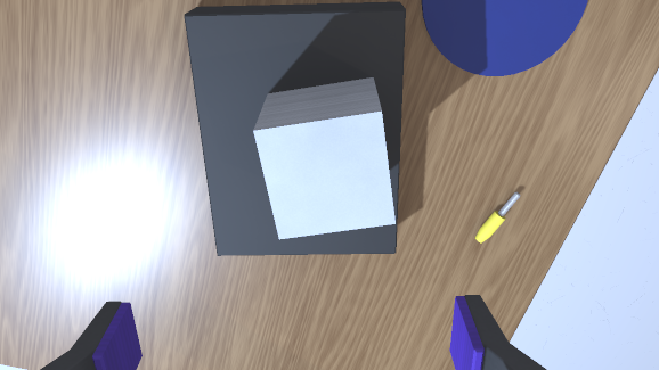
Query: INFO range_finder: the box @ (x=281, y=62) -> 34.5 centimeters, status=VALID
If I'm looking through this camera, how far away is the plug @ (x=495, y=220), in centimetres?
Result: 42.6 cm
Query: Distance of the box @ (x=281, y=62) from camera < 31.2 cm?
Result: no
